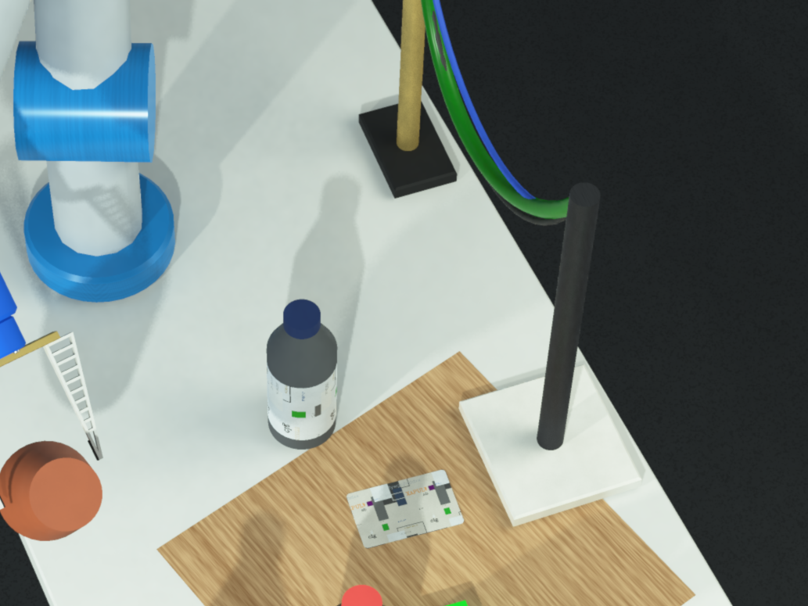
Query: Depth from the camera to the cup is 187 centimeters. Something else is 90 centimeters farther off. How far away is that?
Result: That would be 277 centimeters.
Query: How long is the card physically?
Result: The span of the card along its longest direction is 8 centimeters.
